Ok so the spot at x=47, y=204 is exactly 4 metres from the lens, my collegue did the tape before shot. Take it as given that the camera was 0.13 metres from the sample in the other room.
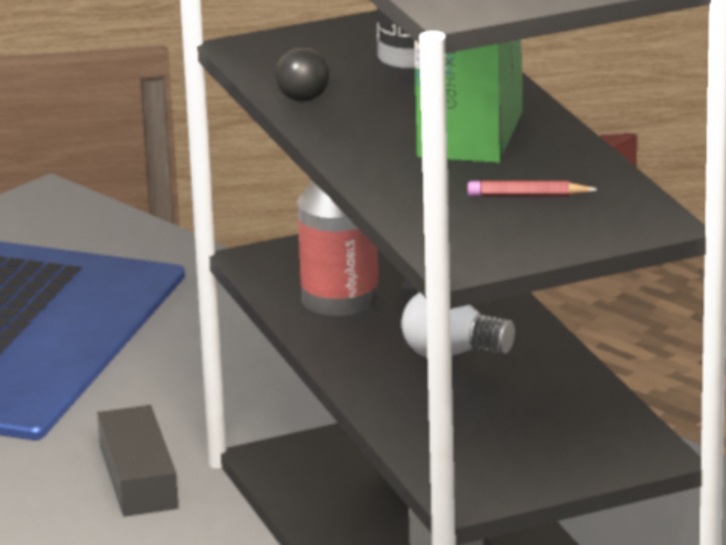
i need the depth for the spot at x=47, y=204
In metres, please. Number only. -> 4
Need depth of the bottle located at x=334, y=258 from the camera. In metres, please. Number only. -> 3.1
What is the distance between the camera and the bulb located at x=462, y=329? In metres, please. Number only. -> 3
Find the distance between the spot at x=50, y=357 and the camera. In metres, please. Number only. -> 3.6
